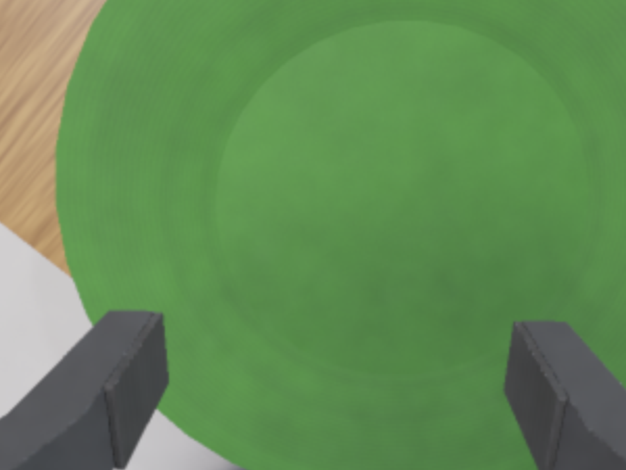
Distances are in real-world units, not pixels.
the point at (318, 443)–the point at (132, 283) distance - 10 cm
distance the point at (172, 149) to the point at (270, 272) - 6 cm
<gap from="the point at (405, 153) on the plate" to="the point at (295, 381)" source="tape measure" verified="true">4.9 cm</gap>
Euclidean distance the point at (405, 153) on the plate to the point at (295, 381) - 4.9 cm
